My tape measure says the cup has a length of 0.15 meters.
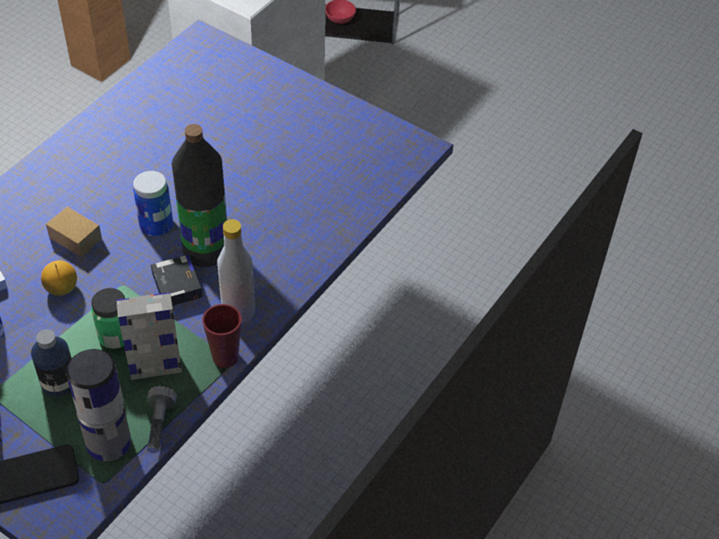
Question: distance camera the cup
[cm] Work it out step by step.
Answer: True size = 15.0 cm (your figure)
Opposite edges: (221, 304), (221, 367)
Apparent size = 367 − 304 = 63 px
Focal length ≈ 1180 px
Depth = focal length × true size ÷ apparent size = 1180 × 15.0 ÷ 63 = 281.0 cm
